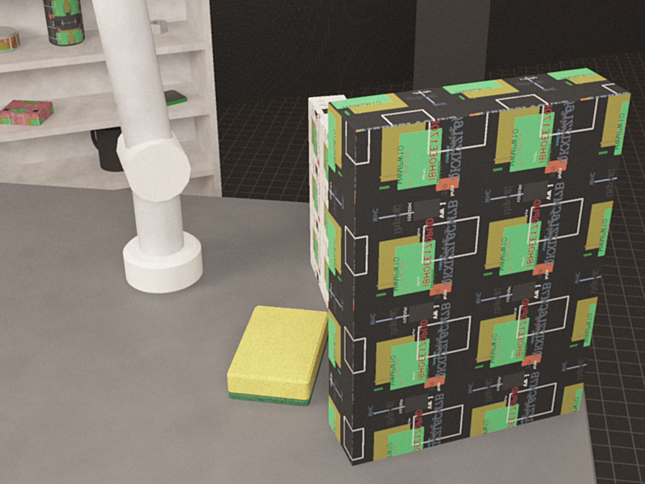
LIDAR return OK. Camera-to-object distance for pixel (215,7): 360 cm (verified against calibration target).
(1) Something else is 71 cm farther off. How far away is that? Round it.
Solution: Going by the figure you gave, it's 431 cm.
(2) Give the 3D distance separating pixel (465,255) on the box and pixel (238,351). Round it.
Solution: I get 27 cm.
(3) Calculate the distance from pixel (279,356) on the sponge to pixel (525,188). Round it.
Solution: I get 30 cm.
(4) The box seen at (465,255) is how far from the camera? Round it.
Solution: 74 cm.
